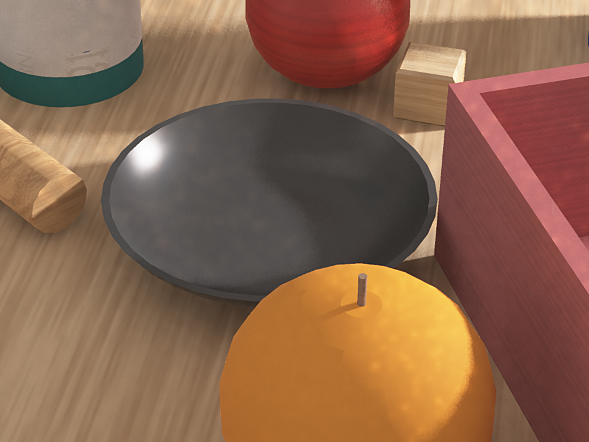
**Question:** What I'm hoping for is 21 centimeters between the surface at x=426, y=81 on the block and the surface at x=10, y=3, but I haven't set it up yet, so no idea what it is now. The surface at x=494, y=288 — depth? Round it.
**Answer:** 50 centimeters.

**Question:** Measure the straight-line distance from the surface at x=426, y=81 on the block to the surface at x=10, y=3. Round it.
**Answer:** 17 centimeters.

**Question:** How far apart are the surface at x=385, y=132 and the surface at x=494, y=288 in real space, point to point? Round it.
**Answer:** 10 centimeters.

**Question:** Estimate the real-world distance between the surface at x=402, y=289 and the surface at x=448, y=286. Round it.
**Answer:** 12 centimeters.

